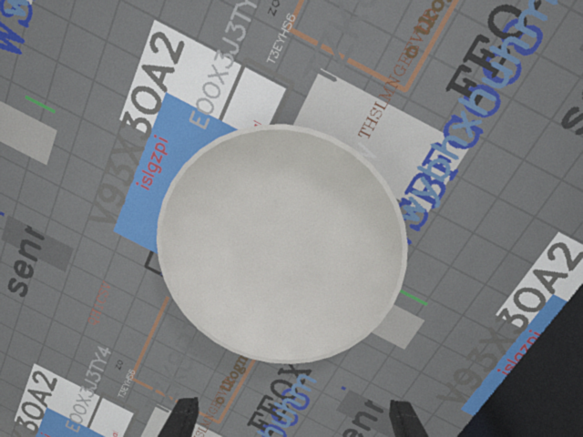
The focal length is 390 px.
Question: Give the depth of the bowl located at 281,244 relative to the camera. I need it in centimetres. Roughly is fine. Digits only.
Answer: 27

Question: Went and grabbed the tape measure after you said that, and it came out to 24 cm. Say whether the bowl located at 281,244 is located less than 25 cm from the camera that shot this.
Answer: Yes.

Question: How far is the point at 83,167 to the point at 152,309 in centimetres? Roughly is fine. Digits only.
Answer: 10

